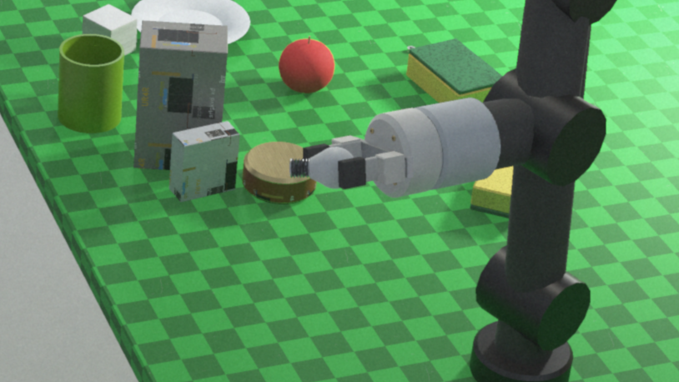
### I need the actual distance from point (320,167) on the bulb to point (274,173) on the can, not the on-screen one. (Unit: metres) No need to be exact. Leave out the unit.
0.6

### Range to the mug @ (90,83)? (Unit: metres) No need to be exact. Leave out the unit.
2.5

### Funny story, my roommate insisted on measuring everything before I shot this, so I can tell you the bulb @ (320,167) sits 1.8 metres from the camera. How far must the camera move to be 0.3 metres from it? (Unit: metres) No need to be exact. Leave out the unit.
1.5

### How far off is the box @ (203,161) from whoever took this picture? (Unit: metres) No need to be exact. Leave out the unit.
2.4

